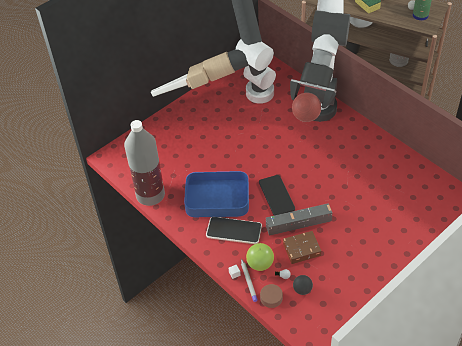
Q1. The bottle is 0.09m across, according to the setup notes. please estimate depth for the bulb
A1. ~2.19m.

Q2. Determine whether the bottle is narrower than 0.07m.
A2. No.

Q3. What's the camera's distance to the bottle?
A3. ~2.24m.

